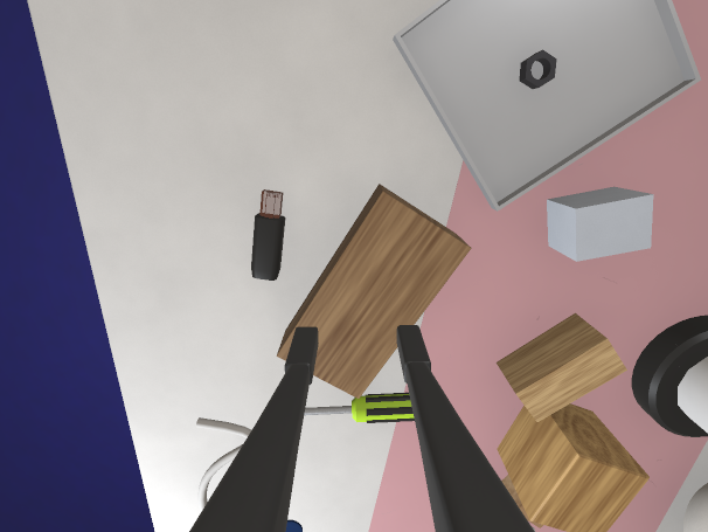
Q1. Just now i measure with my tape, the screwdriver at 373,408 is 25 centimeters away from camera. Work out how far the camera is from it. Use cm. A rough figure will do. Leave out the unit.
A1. 25

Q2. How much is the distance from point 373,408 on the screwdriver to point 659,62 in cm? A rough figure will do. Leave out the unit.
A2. 25

